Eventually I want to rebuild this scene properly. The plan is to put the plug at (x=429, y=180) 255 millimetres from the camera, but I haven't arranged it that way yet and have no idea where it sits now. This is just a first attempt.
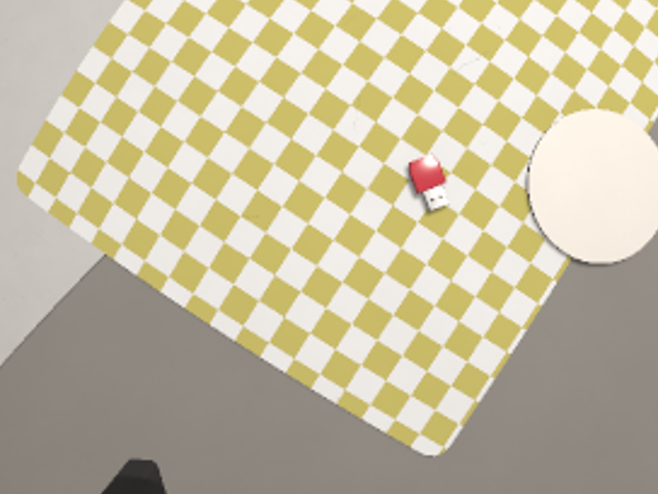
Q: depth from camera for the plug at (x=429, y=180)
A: Its depth is about 353 millimetres.
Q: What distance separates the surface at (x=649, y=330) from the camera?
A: 365 millimetres from the camera.
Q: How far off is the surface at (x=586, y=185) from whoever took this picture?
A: Approximately 357 millimetres.
